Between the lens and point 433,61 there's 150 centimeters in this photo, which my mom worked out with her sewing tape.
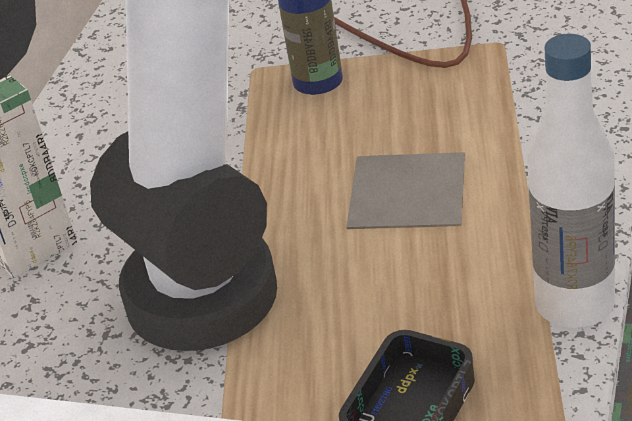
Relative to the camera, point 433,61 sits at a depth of 150 centimeters.
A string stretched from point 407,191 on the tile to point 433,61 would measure 21 centimeters.
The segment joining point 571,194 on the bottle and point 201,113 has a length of 29 centimeters.
